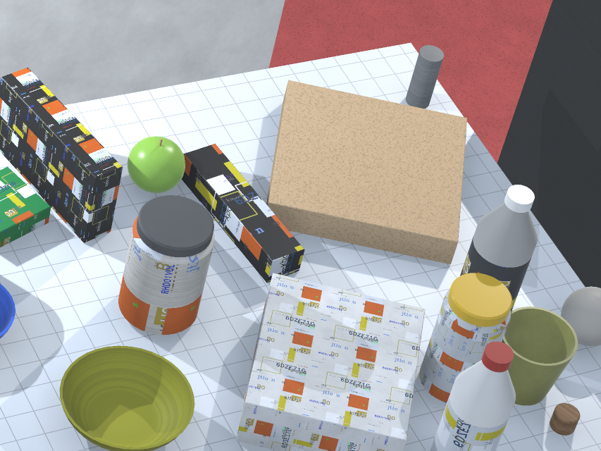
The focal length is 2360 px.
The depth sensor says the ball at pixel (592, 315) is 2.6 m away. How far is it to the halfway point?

That comes to 1.3 m.

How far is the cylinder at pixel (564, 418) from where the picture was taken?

The camera is 2.53 m from the cylinder at pixel (564, 418).

